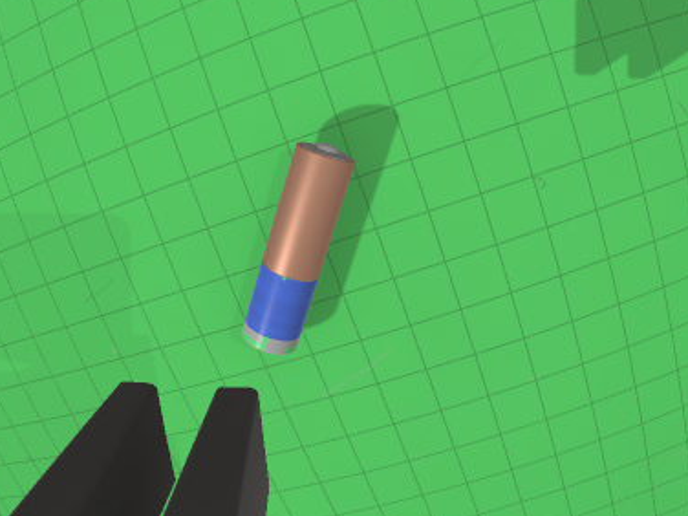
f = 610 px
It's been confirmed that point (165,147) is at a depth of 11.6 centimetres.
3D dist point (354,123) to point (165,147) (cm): 3.8
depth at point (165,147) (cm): 11.6
